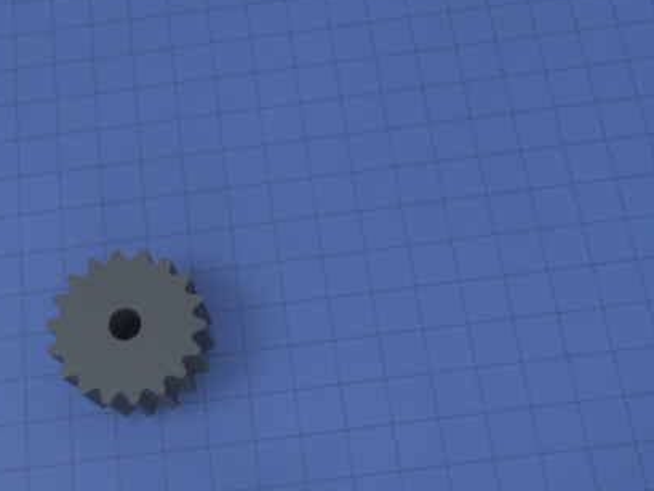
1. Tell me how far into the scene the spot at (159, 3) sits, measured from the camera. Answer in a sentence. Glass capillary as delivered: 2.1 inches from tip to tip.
Relative to the camera, the spot at (159, 3) sits at a depth of 7.6 inches.
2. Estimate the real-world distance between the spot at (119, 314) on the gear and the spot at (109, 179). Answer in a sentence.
The 3D distance between the spot at (119, 314) on the gear and the spot at (109, 179) comes to 1.4 inches.
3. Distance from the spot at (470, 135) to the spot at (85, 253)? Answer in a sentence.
Measured point to point, the spot at (85, 253) and the spot at (470, 135) are 3.3 inches apart.
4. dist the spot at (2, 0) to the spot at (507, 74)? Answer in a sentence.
The vector from the spot at (2, 0) to the spot at (507, 74) has a length of 4.5 inches.
